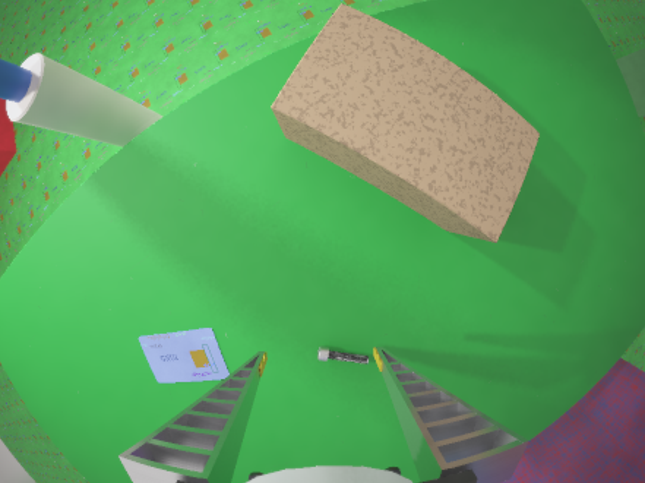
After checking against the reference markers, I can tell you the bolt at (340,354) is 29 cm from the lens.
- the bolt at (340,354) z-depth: 29 cm
